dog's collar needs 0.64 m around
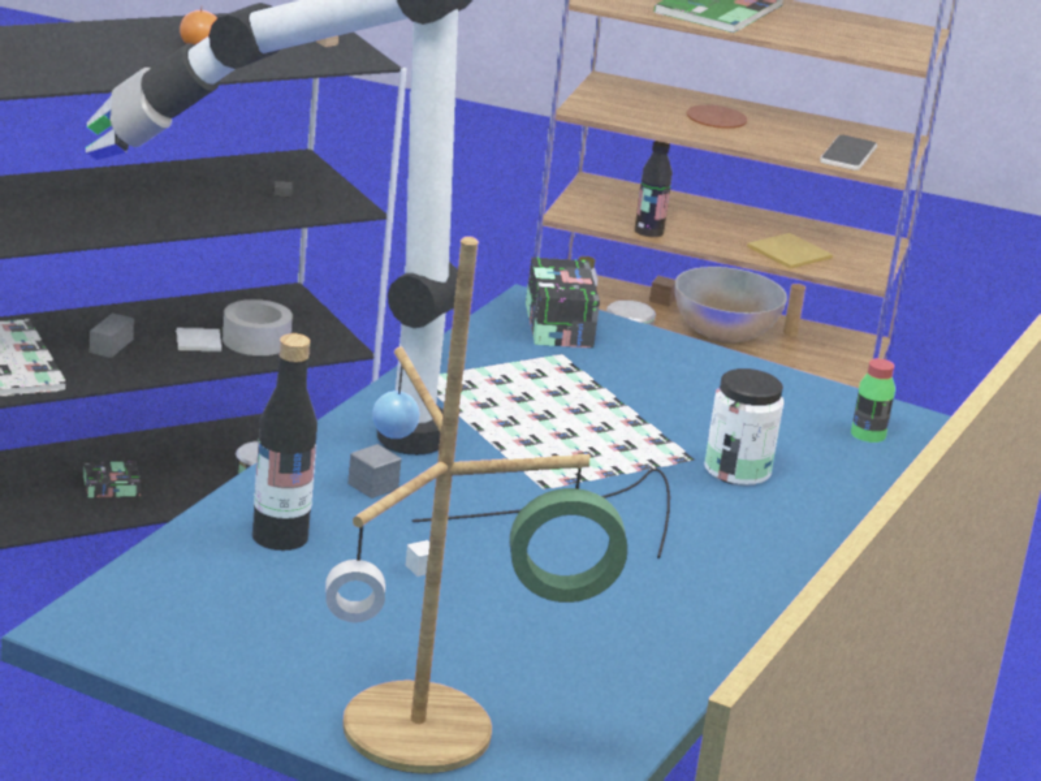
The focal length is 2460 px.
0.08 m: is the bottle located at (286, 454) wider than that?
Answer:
no
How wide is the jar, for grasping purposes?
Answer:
about 0.08 m
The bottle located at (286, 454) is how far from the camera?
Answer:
about 2.53 m
